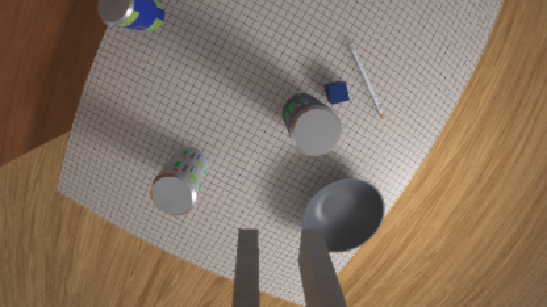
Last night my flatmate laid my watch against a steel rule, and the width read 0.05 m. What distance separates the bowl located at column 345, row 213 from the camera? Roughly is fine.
0.54 m
